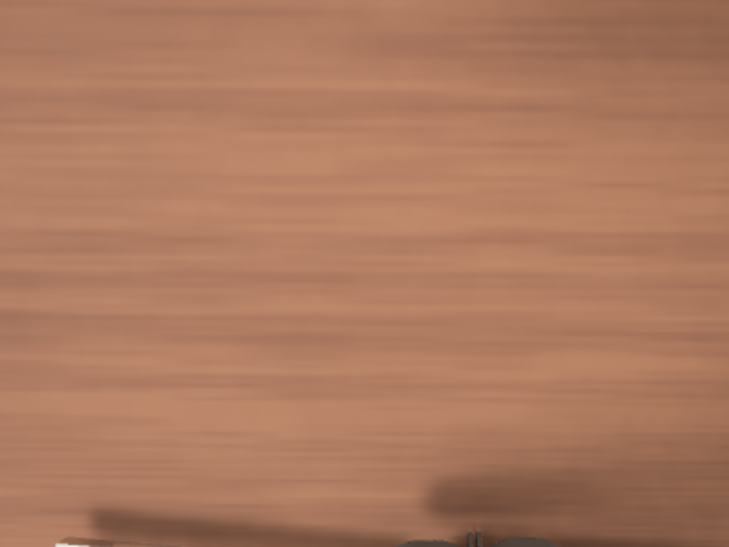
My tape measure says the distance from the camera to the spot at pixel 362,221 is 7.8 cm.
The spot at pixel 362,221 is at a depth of 7.8 cm.
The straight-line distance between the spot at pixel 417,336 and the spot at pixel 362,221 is 1.8 cm.
